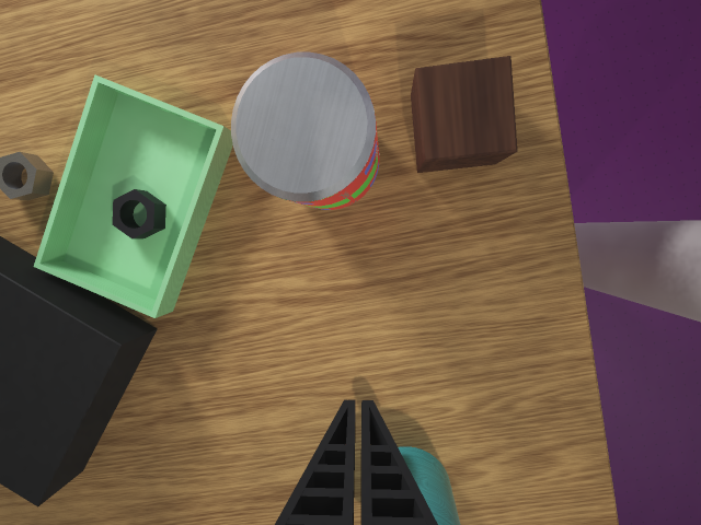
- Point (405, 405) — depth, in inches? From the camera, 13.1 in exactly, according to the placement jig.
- 13.1 in
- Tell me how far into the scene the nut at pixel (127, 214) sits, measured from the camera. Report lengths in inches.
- about 12.9 in
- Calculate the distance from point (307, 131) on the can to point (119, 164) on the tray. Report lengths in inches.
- about 7.8 in
